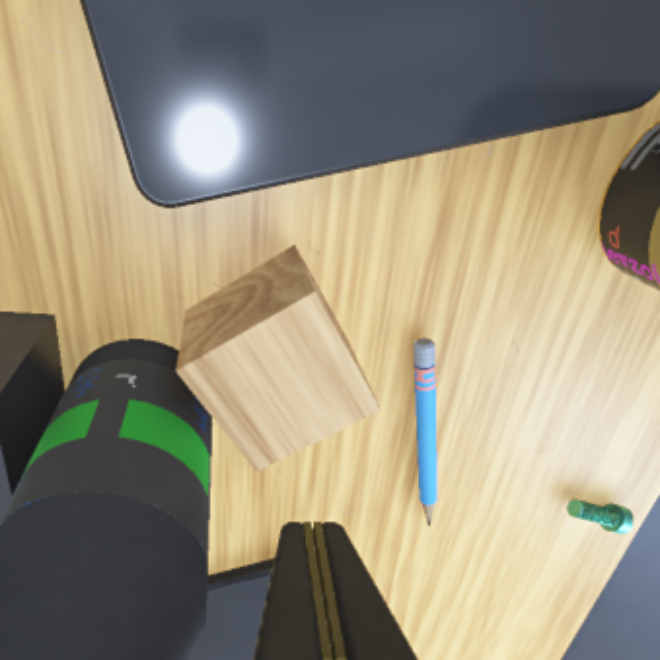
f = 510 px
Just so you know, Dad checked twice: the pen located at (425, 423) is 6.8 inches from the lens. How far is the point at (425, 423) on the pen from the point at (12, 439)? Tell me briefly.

Straight line: 4.9 inches.

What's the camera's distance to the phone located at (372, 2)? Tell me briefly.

4.7 inches from the camera.

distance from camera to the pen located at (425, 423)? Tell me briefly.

The camera is 6.8 inches from the pen located at (425, 423).

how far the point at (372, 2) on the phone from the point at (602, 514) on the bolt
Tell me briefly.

7.4 inches

